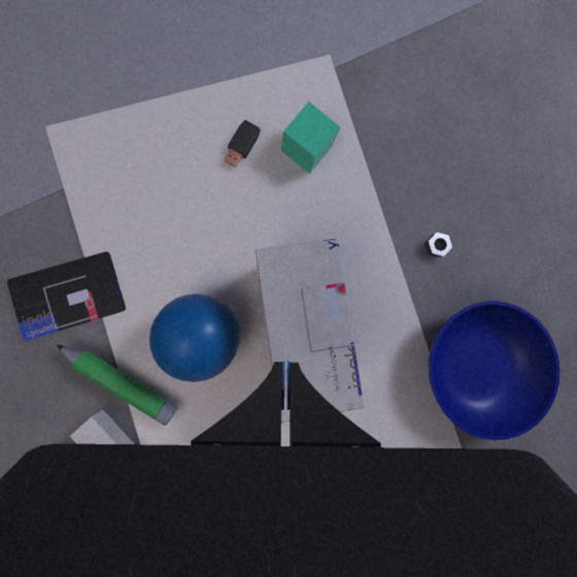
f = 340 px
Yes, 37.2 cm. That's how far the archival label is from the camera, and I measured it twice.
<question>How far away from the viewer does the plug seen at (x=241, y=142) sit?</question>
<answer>Approx. 29.5 cm.</answer>
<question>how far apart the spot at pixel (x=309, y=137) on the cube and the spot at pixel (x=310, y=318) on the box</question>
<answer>Approx. 15.6 cm.</answer>
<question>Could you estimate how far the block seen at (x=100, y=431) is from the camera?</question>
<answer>Approx. 26.3 cm.</answer>
